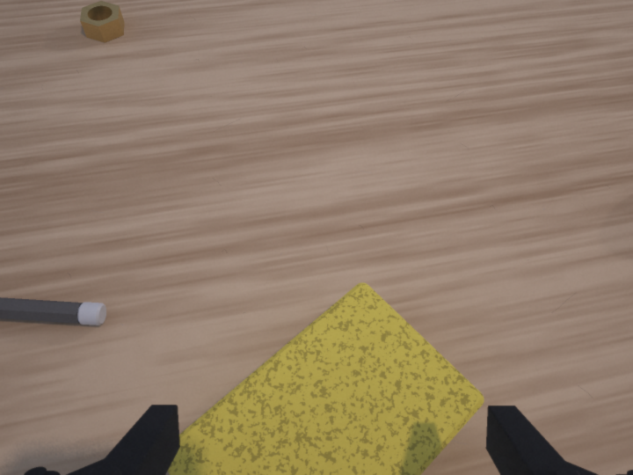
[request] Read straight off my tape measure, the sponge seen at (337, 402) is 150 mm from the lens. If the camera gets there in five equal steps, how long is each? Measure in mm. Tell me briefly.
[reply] That would be 30 mm.
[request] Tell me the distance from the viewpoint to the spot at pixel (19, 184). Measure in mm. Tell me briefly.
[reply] The spot at pixel (19, 184) has a depth from the camera of 223 mm.
